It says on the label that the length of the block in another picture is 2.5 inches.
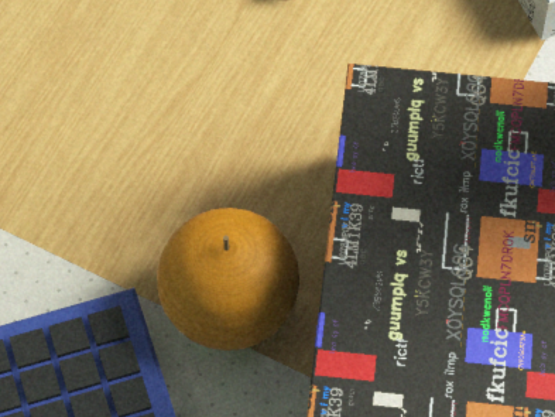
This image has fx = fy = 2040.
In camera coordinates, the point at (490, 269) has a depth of 35.3 inches.
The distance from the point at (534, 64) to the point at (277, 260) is 7.9 inches.
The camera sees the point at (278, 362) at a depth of 38.1 inches.
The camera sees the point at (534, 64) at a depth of 41.3 inches.
